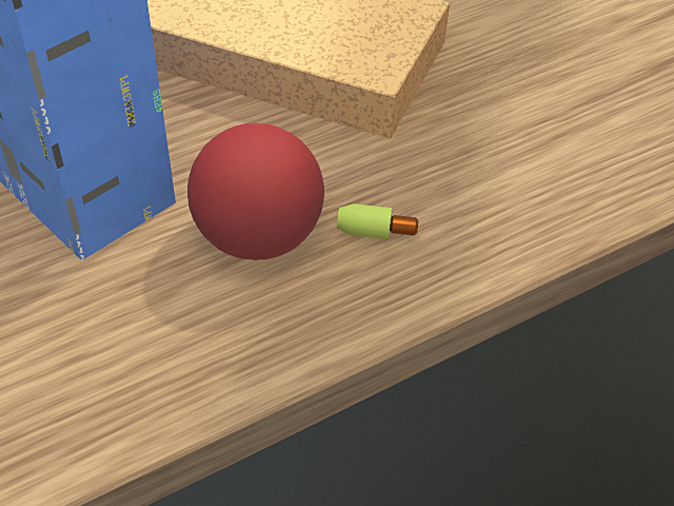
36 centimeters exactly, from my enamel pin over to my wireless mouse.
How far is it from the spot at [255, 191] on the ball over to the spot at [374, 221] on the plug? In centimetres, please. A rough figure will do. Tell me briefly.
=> About 7 centimeters.
